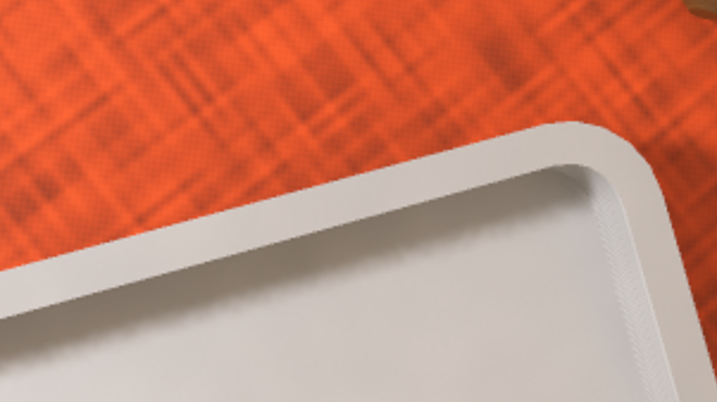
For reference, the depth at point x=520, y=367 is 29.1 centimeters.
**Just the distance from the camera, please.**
29.1 centimeters

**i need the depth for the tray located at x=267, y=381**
28.4 centimeters

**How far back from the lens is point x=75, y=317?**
28 centimeters

